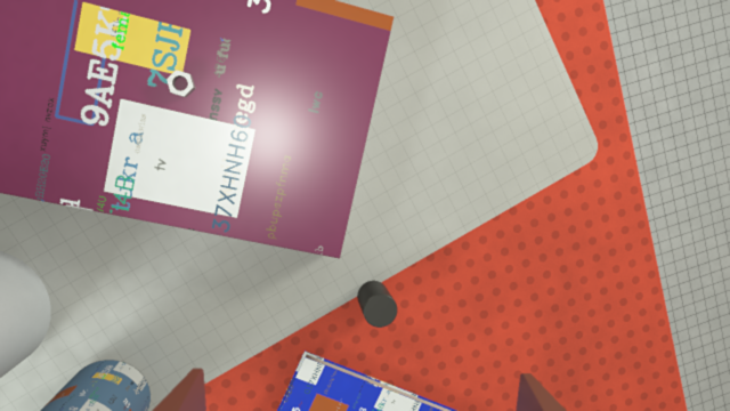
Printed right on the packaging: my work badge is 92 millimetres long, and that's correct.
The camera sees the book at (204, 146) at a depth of 288 millimetres.
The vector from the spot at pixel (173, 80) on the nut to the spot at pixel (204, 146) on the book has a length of 40 millimetres.
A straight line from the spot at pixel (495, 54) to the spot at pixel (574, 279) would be 177 millimetres long.
